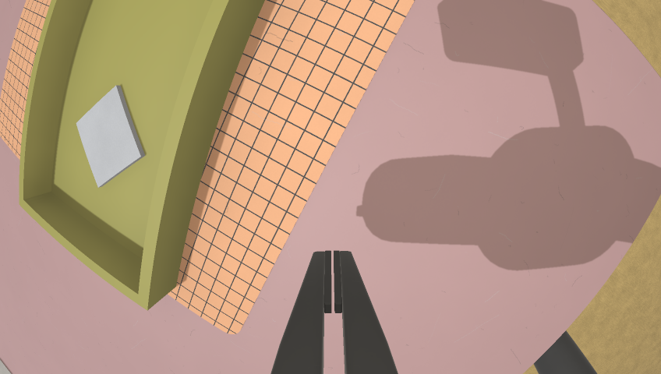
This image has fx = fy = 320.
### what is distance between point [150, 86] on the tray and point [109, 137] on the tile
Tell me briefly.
Between point [150, 86] on the tray and point [109, 137] on the tile, the distance is 4.3cm.

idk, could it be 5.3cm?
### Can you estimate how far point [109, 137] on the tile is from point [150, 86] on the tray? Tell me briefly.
The Euclidean distance from point [150, 86] on the tray to point [109, 137] on the tile measures 4.3cm.

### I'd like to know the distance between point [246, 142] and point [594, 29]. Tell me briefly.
A string stretched from point [246, 142] to point [594, 29] would measure 20.1cm.

